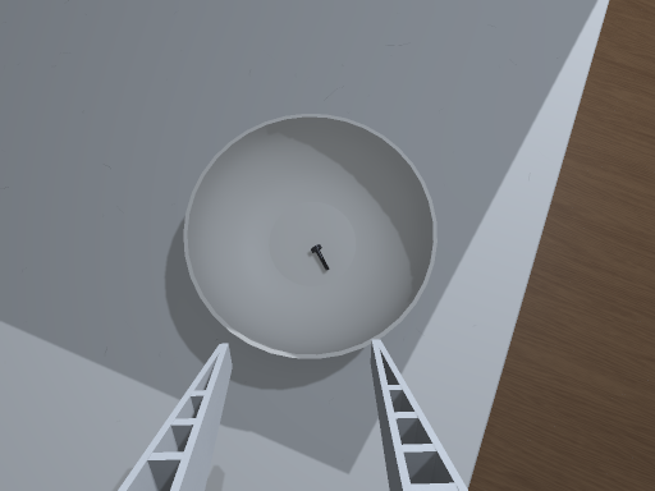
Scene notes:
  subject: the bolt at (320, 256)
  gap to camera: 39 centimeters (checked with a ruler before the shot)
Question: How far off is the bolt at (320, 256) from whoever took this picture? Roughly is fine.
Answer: 39 centimeters

